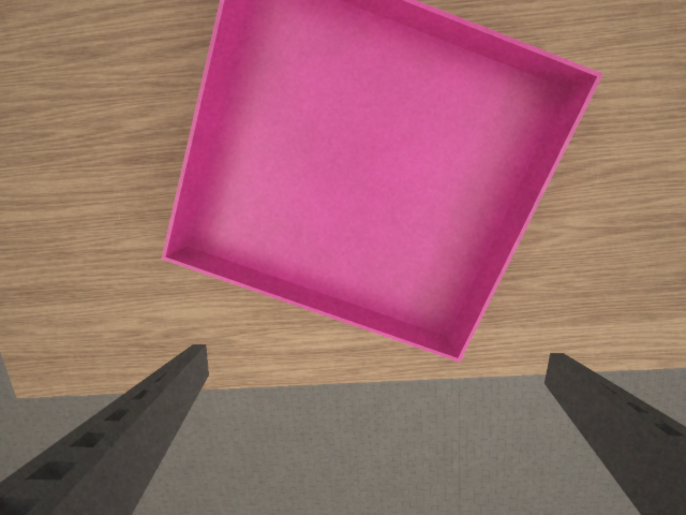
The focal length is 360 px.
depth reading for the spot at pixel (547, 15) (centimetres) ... 31
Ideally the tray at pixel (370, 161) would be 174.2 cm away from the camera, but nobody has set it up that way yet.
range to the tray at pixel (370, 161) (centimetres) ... 34.4
